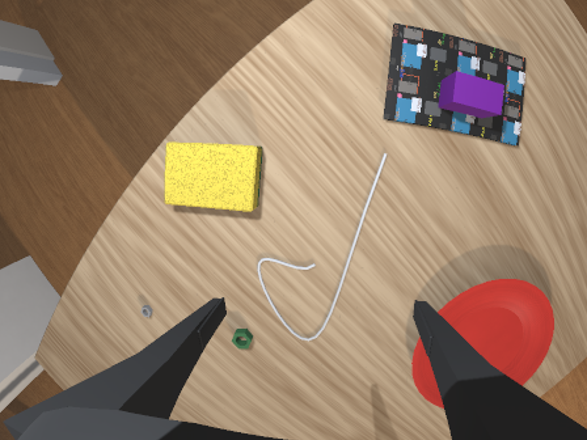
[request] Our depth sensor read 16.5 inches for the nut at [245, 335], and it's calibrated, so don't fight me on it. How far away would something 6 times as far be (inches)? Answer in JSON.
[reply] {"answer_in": 99}
